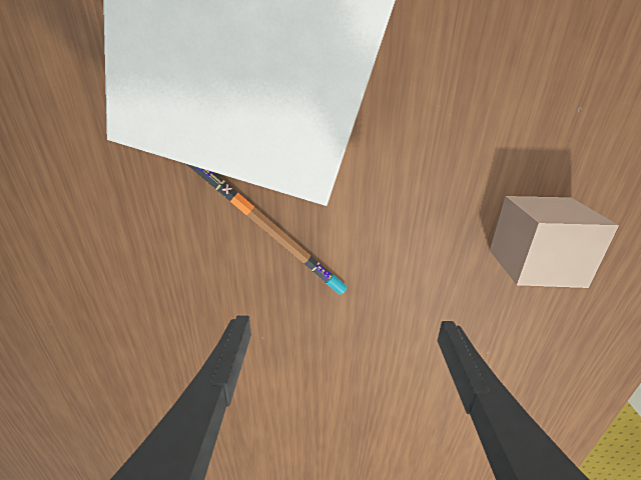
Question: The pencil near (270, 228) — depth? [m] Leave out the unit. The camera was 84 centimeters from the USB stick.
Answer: 0.198

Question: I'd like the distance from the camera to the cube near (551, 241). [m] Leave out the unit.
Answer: 0.158

